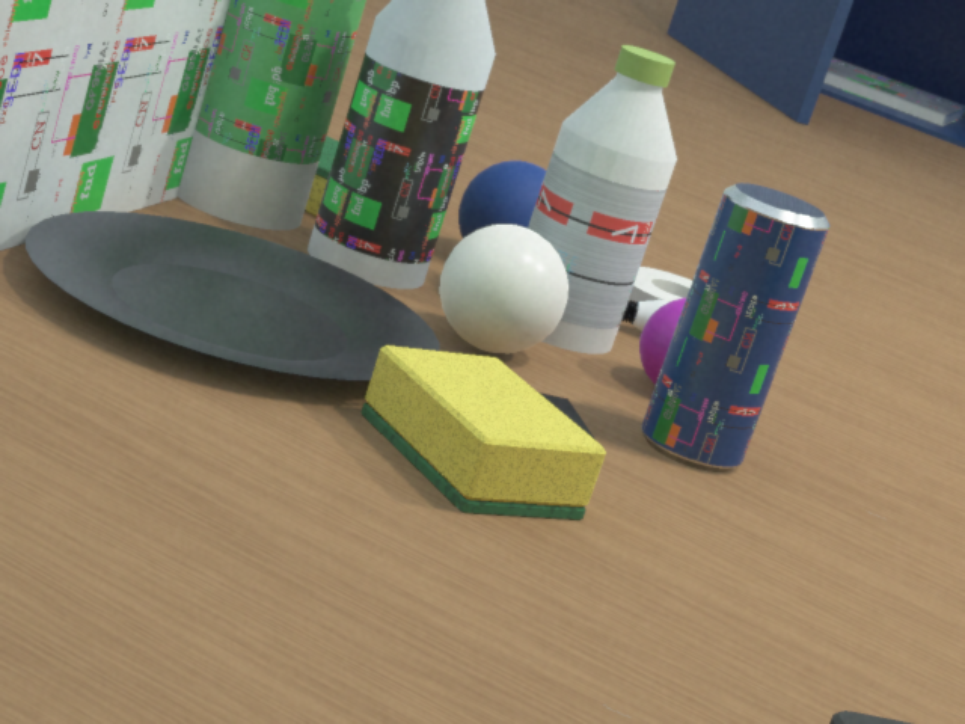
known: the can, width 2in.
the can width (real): 2in
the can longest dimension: 5.3in
